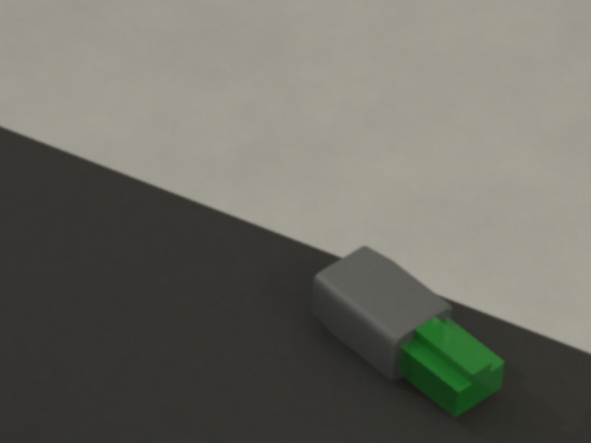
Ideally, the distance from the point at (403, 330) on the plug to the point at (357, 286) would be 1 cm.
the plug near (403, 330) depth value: 68.5 cm
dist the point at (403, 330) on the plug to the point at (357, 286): 1.4 cm
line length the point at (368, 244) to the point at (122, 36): 19.8 cm
